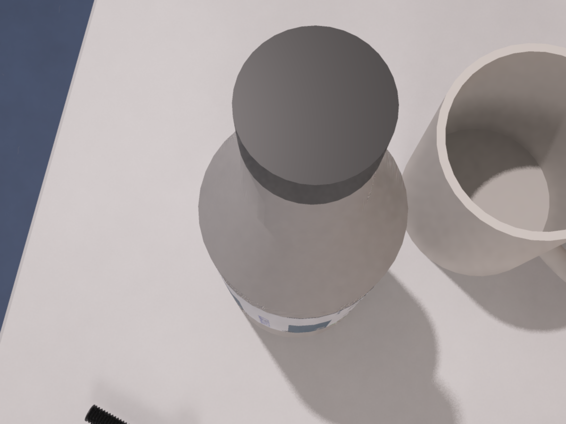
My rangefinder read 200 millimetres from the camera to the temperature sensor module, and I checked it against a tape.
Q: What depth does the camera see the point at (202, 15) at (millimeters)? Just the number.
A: 404
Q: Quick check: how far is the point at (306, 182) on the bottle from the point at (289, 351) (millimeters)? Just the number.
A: 232
